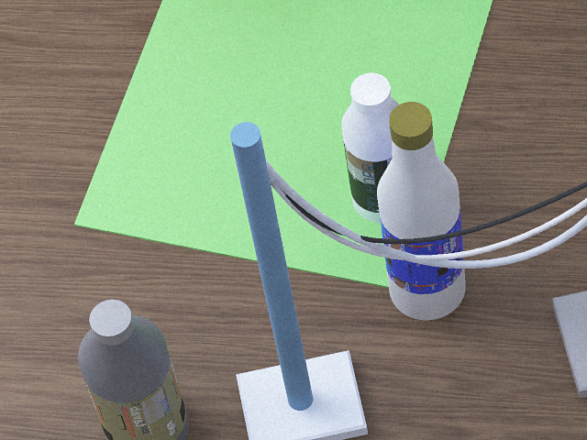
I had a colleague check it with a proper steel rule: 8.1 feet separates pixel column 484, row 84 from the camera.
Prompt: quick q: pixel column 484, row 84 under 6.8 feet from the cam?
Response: Nope.

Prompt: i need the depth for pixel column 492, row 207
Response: 7.8 feet.

